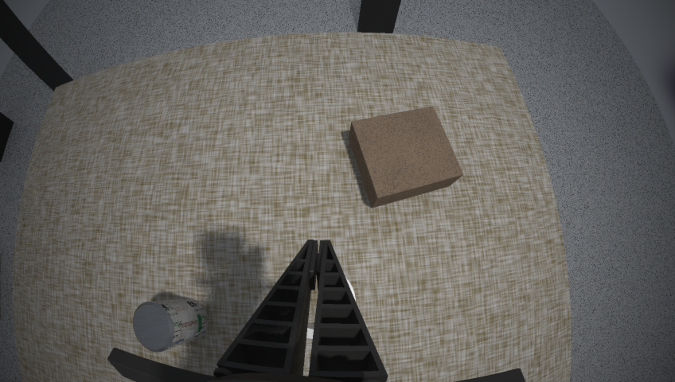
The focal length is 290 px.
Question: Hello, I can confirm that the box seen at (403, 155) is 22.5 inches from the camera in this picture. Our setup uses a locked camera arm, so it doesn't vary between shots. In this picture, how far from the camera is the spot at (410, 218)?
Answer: 24.1 inches

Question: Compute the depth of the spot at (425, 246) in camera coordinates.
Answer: 23.4 inches

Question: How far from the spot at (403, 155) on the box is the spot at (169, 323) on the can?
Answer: 21.1 inches

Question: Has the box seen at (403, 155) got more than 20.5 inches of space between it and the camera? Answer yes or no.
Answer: Yes

